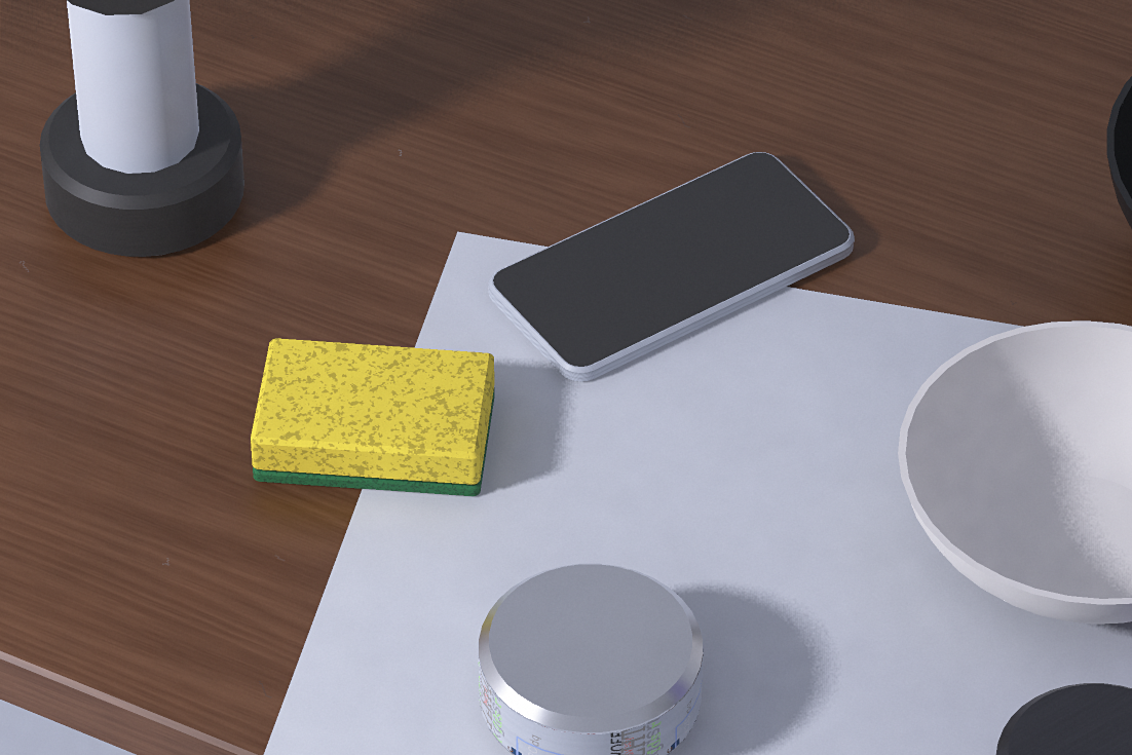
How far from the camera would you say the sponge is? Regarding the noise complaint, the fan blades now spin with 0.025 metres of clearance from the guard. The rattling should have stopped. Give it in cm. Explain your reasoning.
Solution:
Actual size ≈ 9.3 cm
Endpoints: (257, 409), (489, 425)
Apparent size = √((489 − 257)² + (425 − 409)²) = 233 px
Focal length ≈ 4640 px
Distance = focal length × actual size ÷ apparent size = 4640 × 9.3 ÷ 233 = 185.2 cm
